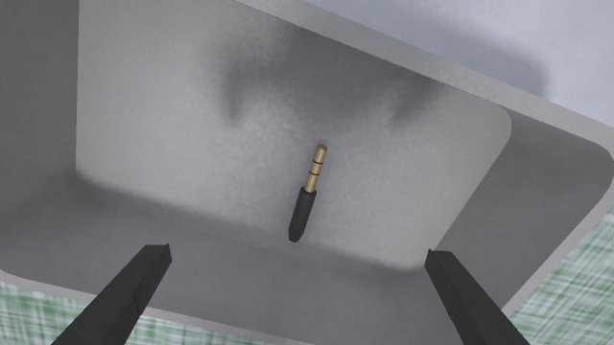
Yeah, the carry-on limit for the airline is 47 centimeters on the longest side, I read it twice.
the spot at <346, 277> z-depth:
21 centimeters
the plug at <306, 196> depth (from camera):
18 centimeters
